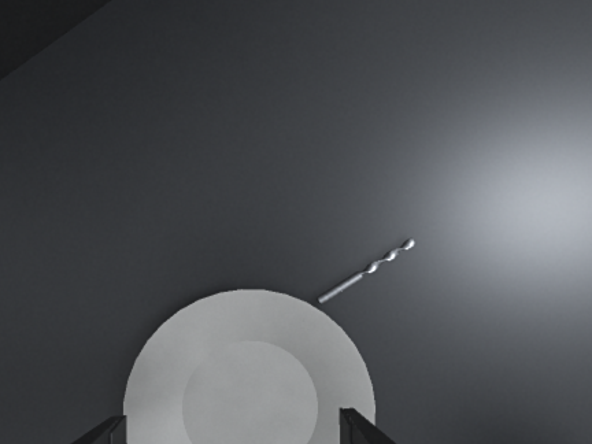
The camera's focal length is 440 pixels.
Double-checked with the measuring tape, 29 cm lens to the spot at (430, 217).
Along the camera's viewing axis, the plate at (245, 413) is 26.9 cm out.
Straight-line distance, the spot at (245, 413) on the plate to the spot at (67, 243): 15.5 cm.
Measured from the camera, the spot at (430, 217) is 29 cm away.
